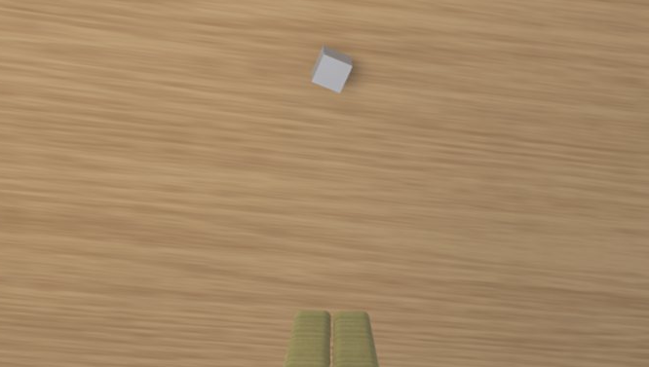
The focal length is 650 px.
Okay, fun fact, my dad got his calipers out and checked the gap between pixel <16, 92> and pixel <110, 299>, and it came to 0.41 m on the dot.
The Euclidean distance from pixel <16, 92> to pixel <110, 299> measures 0.41 m.
